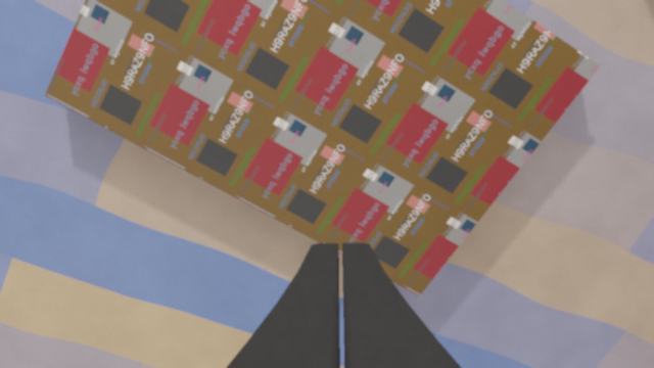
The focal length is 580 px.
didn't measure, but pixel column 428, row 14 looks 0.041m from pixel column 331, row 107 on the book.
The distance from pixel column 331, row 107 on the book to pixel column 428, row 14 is 0.063m.
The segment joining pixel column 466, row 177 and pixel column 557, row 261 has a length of 0.094m.
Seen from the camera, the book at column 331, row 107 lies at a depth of 0.288m.
